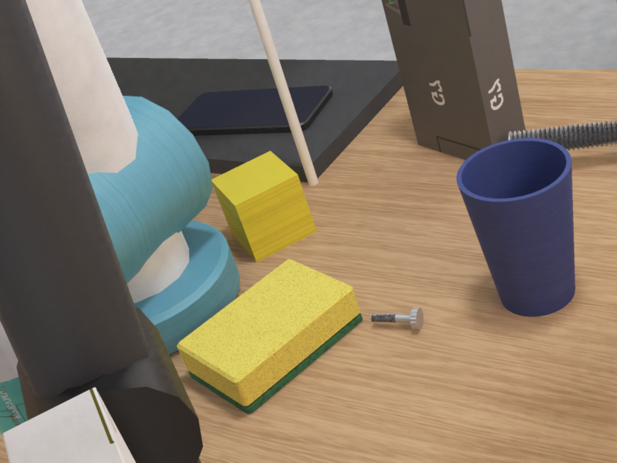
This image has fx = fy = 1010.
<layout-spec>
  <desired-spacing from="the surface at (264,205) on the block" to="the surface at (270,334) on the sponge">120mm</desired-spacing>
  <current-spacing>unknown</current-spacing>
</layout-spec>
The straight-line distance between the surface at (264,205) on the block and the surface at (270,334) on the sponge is 139mm.
